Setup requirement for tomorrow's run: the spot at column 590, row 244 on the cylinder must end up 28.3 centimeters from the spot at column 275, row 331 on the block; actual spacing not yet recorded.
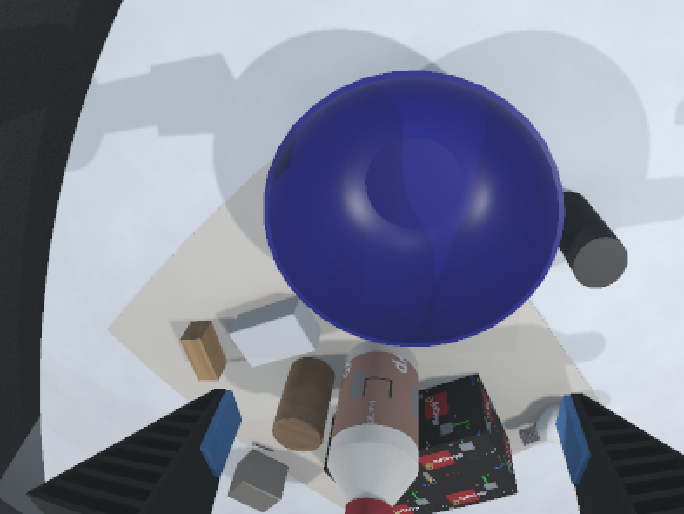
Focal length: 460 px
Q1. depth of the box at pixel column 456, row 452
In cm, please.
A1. The depth is 31.4 centimeters.

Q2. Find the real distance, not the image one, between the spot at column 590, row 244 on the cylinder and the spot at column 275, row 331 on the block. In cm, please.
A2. roughly 22.2 centimeters

